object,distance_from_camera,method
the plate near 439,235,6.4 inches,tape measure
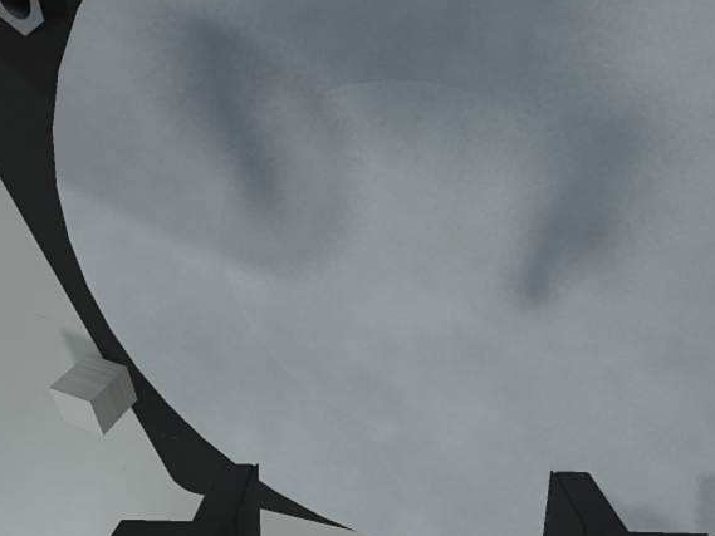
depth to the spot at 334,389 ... 8.7 inches
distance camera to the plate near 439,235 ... 6.4 inches
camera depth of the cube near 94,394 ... 10.3 inches
